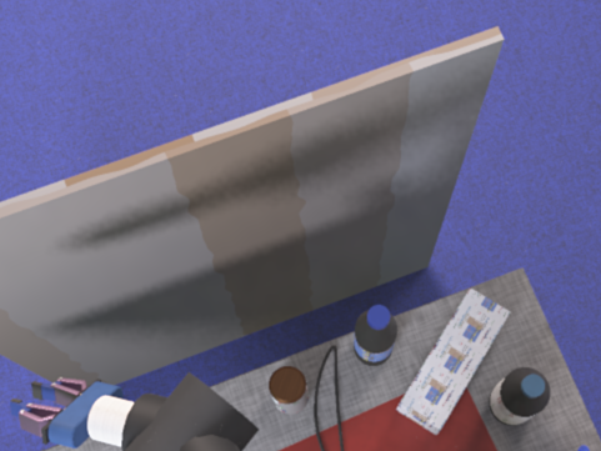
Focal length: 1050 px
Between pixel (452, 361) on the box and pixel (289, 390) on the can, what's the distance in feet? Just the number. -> 0.8
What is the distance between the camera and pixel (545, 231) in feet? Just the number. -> 8.3
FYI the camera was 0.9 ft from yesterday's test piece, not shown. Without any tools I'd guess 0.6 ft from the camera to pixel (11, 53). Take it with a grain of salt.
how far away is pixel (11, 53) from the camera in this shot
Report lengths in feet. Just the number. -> 8.9
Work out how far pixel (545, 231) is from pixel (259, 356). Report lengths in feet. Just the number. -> 2.5
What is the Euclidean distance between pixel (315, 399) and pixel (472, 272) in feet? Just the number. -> 3.3
